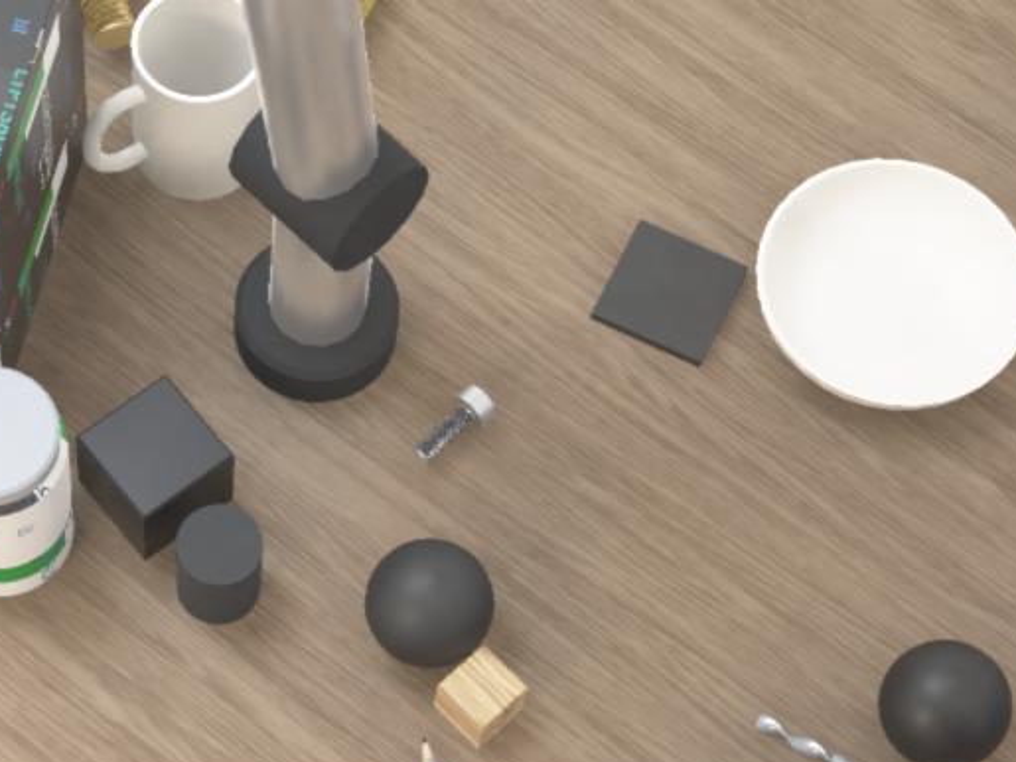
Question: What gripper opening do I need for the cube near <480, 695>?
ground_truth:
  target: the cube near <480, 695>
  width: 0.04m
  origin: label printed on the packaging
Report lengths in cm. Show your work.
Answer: Actual span = 4.0 cm (from the question)
There's nothing to calculate: the width is 4.0 cm.
